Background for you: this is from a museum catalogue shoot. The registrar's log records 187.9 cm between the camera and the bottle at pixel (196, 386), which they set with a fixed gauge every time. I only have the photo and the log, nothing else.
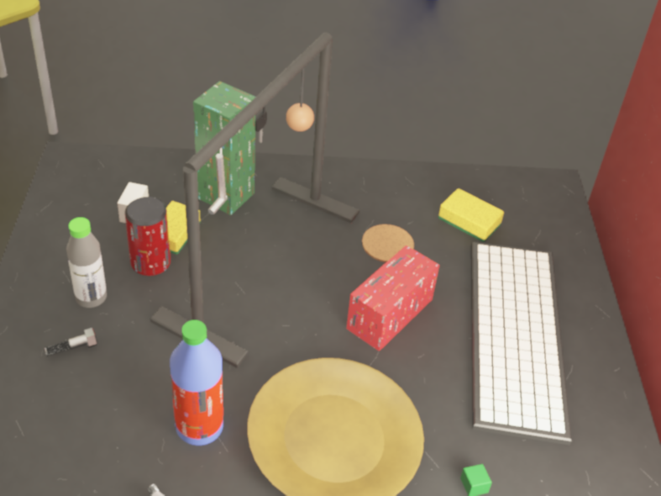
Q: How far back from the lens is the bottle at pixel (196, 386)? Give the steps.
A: Distance from the camera ≈ 187.9 cm (from the question)
No estimate is needed, so the answer is 187.9 cm.
